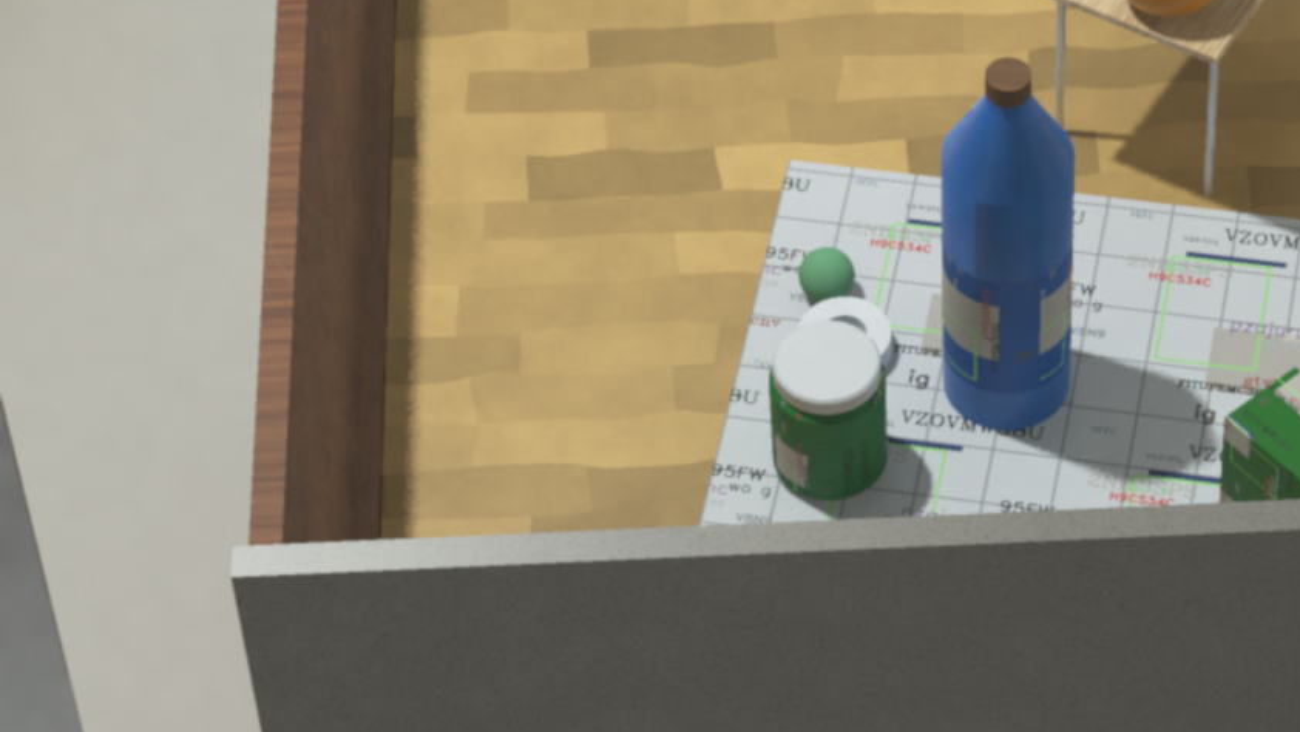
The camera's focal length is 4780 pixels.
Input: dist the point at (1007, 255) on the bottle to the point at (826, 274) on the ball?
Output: The segment joining the point at (1007, 255) on the bottle and the point at (826, 274) on the ball has a length of 0.22 metres.
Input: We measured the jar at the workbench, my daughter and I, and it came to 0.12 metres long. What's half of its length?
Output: Going by the figure you gave, it's 0.06 metres.
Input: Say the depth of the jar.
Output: Seen from the camera, the jar lies at a depth of 3.09 metres.
